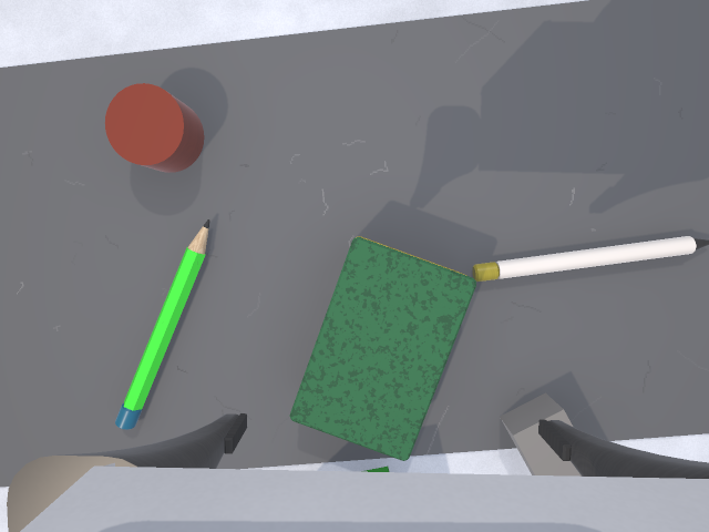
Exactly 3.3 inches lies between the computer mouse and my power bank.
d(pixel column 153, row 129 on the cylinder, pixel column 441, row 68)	5.4 inches
